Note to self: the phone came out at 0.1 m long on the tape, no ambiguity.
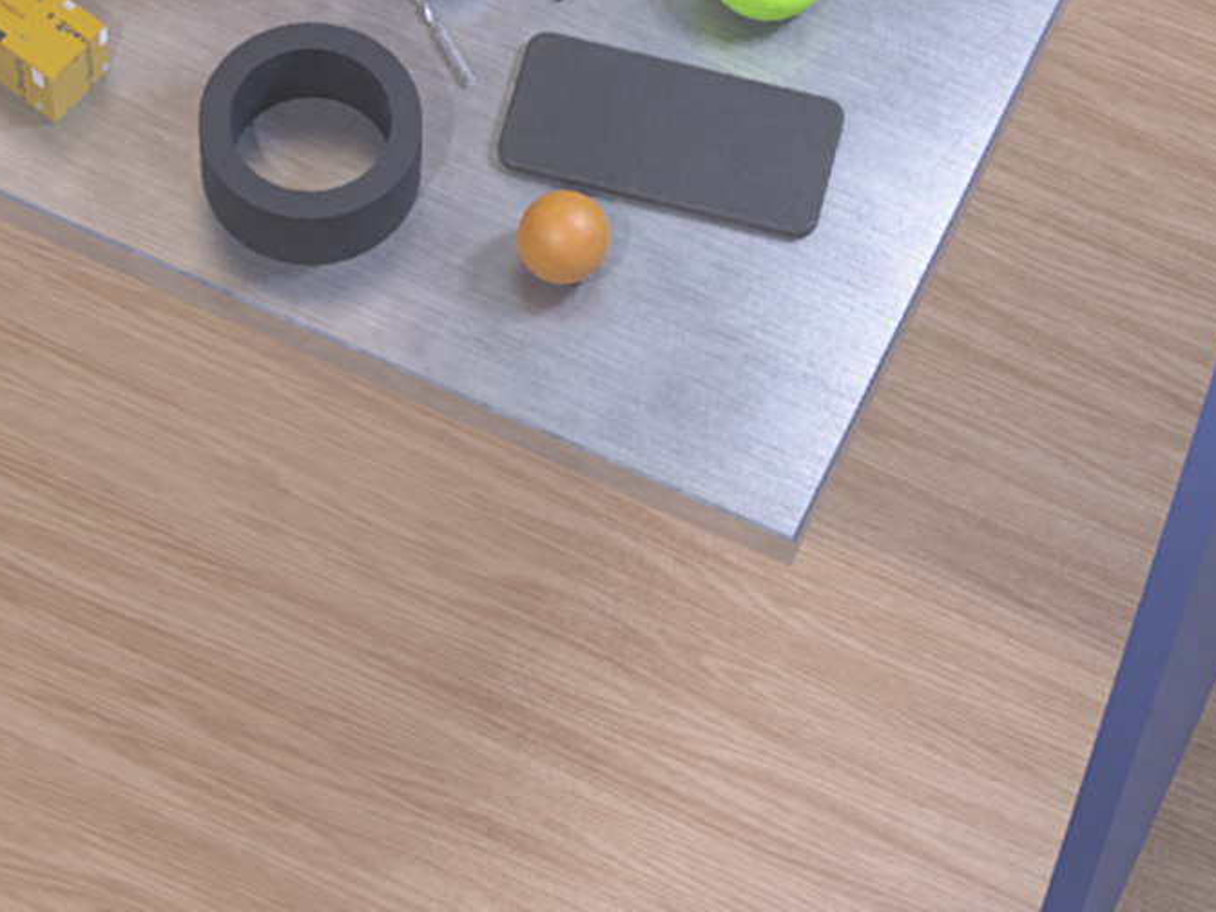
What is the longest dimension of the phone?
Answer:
0.1 m
